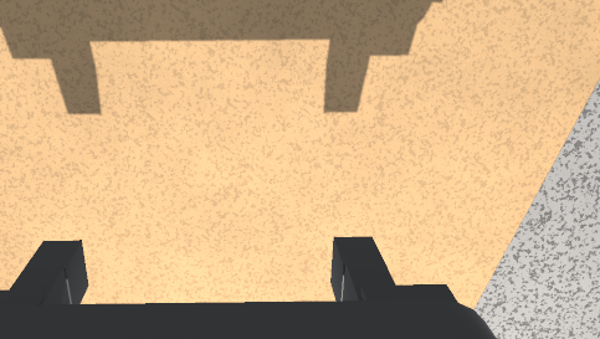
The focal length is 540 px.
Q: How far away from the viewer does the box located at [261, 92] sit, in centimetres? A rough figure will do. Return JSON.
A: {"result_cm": 20}
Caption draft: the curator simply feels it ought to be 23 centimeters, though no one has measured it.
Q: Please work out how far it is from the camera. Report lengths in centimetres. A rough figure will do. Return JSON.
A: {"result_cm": 20}
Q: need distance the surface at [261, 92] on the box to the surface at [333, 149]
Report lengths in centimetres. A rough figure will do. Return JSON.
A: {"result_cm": 4}
